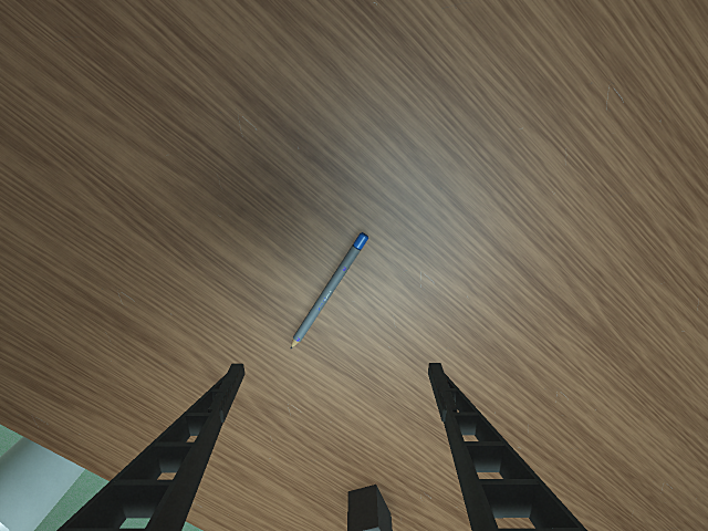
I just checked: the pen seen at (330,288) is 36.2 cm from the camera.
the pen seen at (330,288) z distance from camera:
36.2 cm
